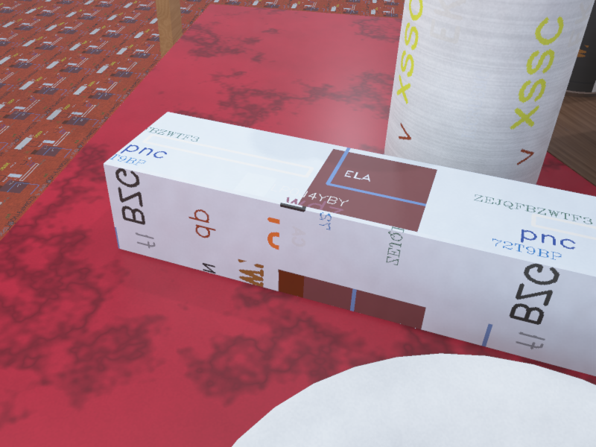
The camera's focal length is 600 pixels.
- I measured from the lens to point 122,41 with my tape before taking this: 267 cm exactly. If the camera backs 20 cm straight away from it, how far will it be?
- 287 cm
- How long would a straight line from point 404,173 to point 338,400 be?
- roughly 8 cm
